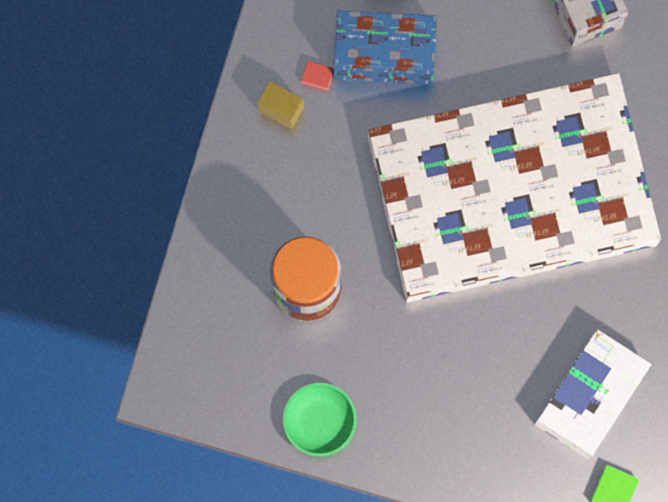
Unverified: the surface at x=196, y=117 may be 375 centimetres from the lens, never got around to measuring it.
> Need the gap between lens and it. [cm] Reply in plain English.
In camera coordinates, the surface at x=196, y=117 has a depth of 367 centimetres.
